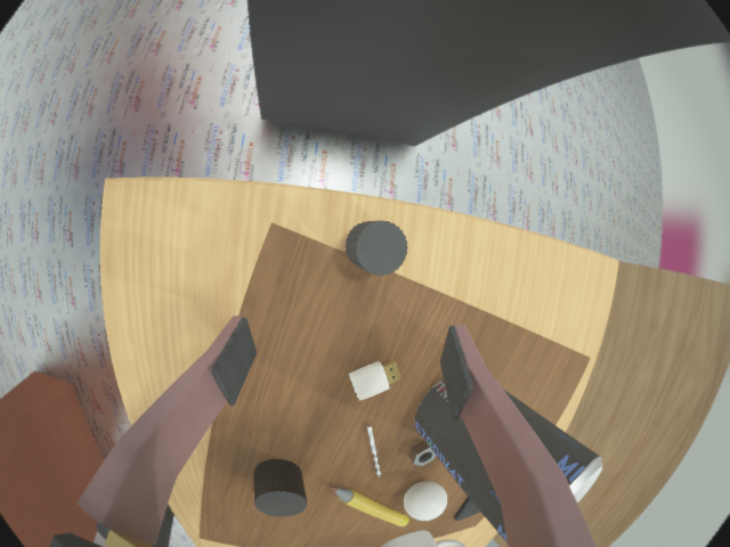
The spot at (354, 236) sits 12.8 cm from the camera.
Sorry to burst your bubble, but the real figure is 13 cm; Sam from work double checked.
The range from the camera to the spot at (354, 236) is 13 cm.
